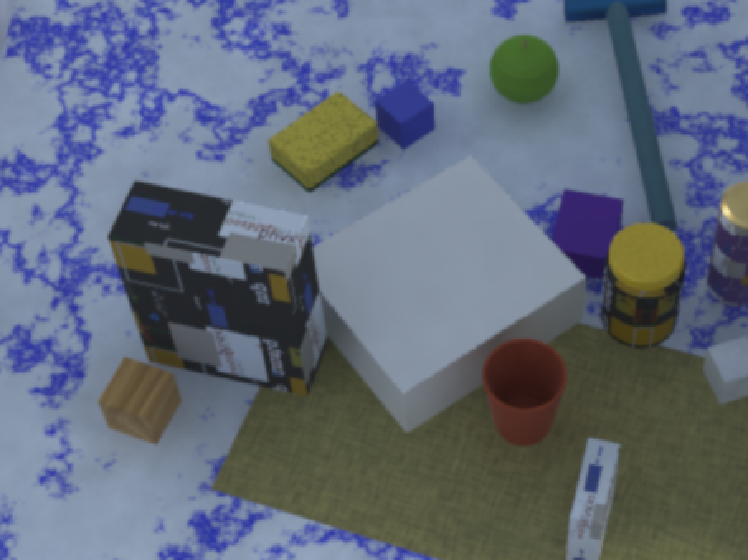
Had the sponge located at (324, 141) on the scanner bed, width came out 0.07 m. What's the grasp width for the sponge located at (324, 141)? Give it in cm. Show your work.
True size = 7.0 cm, as given
Answer: 7.0 cm
